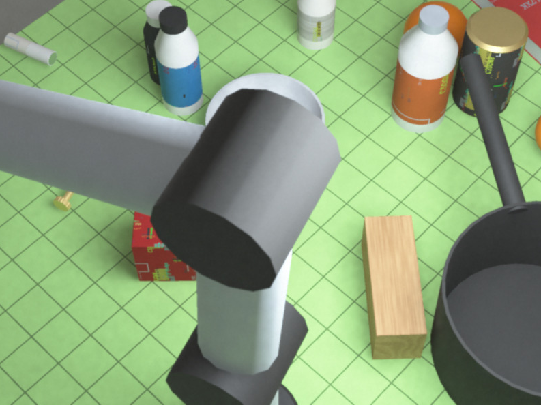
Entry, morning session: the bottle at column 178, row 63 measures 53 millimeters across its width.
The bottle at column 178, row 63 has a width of 53 millimeters.
